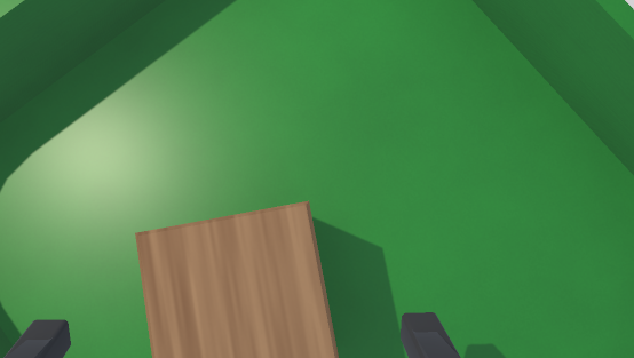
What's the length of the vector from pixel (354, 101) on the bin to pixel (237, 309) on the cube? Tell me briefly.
9.5 centimetres or so.
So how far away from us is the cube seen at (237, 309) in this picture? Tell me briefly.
I'd say 14.1 centimetres.
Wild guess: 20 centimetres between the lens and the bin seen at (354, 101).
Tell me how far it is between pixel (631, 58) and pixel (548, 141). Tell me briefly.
About 4.5 centimetres.
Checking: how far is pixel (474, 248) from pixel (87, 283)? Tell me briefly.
Estimated: 14.1 centimetres.
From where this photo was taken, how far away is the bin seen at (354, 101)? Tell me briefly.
Maybe 20.2 centimetres.
